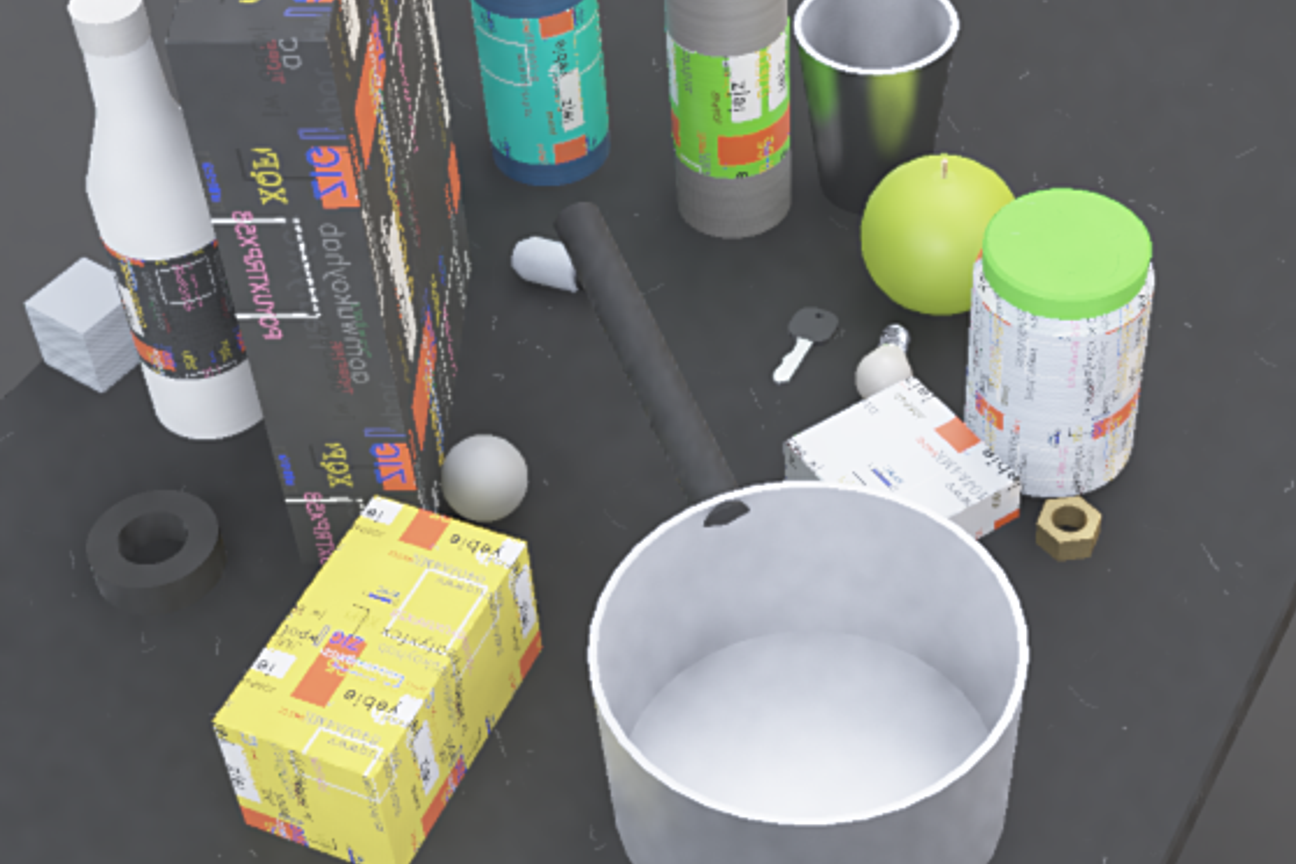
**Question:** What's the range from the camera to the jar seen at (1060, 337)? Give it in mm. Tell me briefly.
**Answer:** The jar seen at (1060, 337) sits about 984 mm away.

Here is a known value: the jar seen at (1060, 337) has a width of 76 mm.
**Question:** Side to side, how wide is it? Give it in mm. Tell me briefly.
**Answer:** It's 76 mm.

